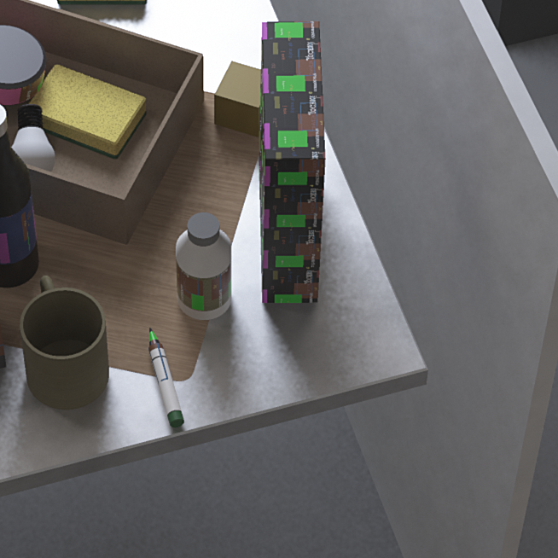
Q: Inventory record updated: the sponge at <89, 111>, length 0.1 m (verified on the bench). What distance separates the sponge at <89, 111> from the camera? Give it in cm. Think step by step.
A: Actual size ≈ 10.0 cm (given)
Edge pixels: (38, 93), (135, 130)
Size in the image = sqrt((135 - 38)^2 + (130 - 93)^2) = 104 px
Focal length ≈ 2260 px
Depth = focal length * actual size / size in the image = 2260 * 10.0 / 104 = 217.3 cm
